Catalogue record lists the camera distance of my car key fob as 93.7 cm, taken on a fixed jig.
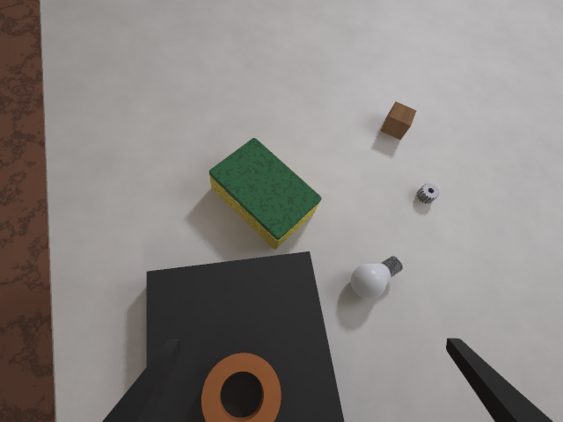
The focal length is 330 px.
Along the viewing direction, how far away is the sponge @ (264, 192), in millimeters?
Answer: 324mm.
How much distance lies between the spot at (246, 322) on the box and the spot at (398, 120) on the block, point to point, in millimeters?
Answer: 284mm.
